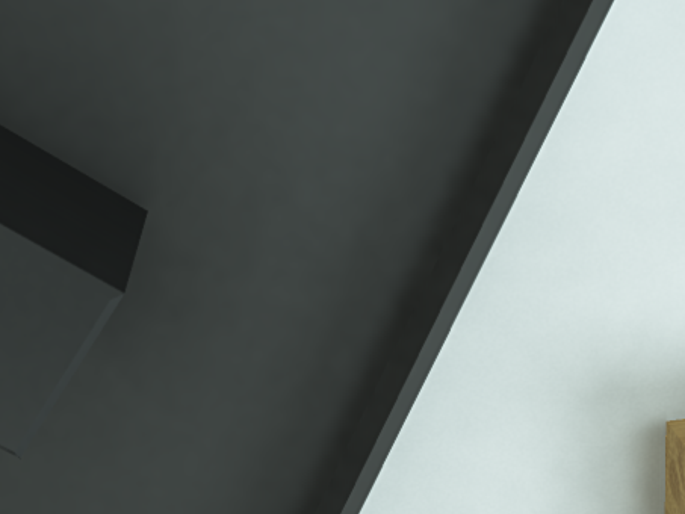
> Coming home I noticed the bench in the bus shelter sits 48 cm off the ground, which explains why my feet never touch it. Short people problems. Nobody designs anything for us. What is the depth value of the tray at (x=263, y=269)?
21 cm
